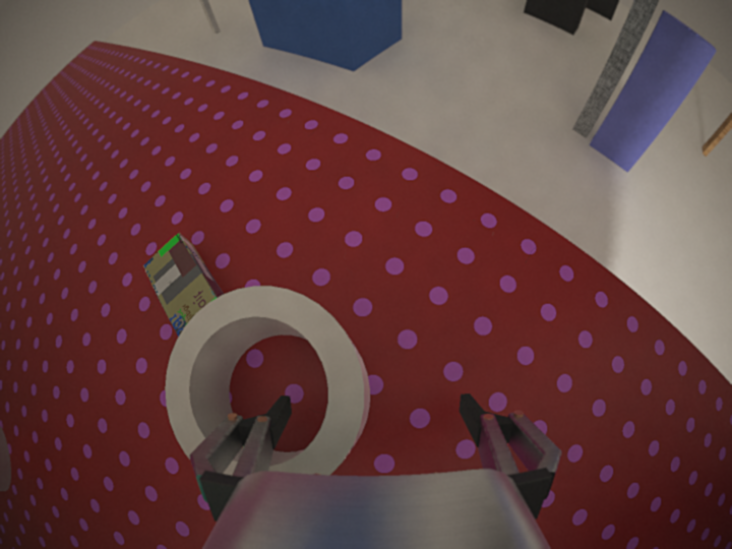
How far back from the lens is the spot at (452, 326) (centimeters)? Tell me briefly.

The depth of the spot at (452, 326) is 20 cm.

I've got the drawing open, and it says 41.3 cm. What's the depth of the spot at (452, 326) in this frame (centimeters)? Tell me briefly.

Seen from the camera, the spot at (452, 326) lies at a depth of 41.3 cm.

